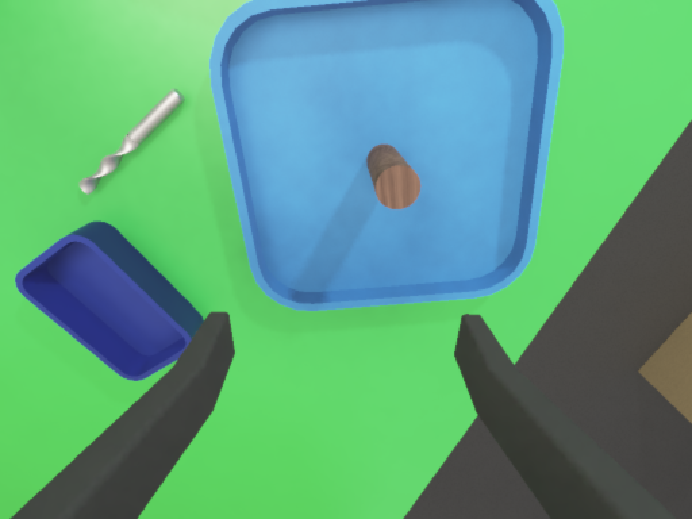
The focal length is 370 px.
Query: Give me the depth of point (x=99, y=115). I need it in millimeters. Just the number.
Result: 272
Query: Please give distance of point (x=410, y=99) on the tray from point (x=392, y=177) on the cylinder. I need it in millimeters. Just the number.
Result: 92
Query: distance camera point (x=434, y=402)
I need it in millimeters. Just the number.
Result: 397
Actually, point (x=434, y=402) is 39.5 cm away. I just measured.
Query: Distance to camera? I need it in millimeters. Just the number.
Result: 395
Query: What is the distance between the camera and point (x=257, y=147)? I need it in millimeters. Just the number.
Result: 278
